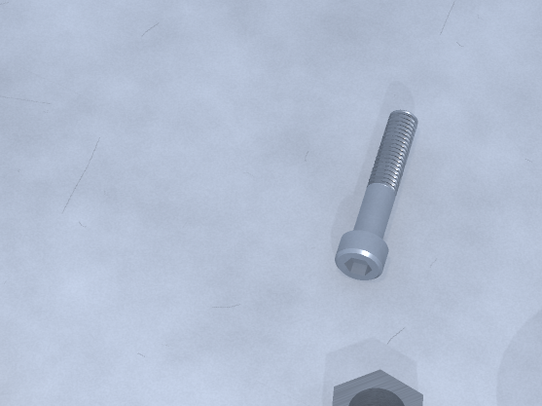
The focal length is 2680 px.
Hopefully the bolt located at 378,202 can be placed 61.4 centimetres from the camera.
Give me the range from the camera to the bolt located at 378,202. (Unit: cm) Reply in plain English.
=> The bolt located at 378,202 sits about 101 centimetres away.
